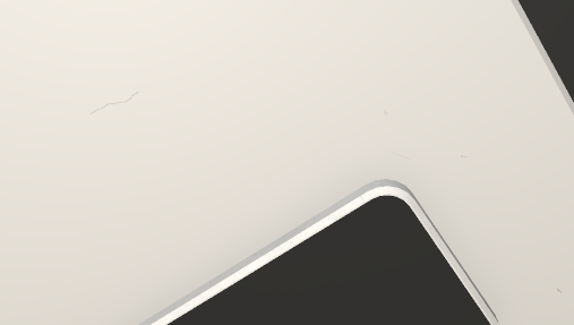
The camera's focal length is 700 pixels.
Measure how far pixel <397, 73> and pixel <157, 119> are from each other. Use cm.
6.7 cm
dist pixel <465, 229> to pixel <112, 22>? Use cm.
11.6 cm
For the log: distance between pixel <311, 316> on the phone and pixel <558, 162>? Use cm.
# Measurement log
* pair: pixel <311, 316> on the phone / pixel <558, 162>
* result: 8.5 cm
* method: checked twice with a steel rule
8.5 cm
